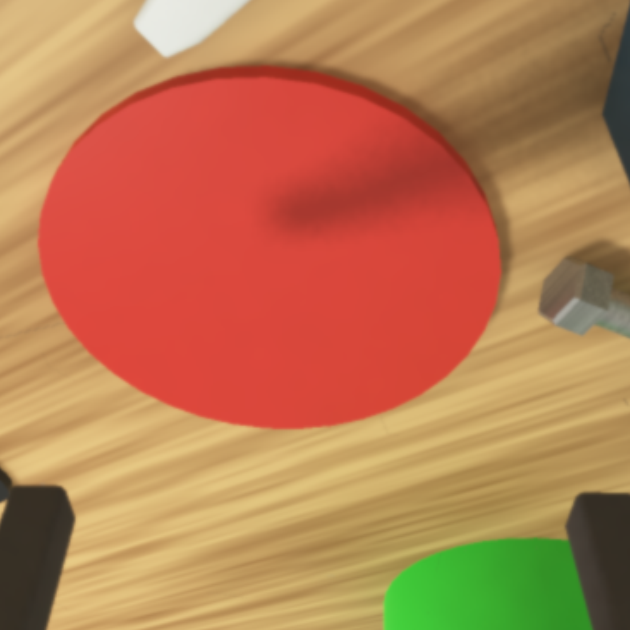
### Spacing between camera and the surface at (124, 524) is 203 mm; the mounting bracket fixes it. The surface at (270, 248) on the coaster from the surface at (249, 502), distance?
Approximately 83 mm

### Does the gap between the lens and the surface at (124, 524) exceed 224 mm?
No

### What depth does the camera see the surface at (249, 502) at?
Approximately 193 mm

